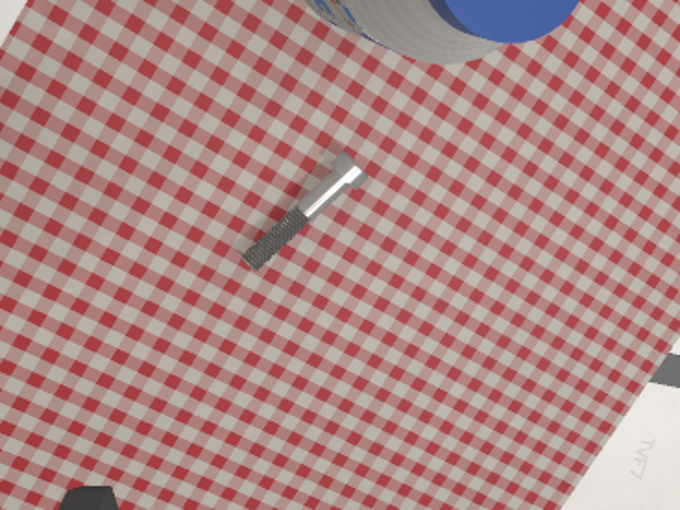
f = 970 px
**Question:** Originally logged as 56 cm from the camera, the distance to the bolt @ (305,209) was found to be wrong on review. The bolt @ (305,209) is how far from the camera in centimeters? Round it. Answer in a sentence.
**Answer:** Seen from the camera, the bolt @ (305,209) lies at a depth of 32 cm.

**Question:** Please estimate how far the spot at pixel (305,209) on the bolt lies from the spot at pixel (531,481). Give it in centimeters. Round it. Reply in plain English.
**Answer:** Straight-line distance, the spot at pixel (305,209) on the bolt to the spot at pixel (531,481): 15 cm.

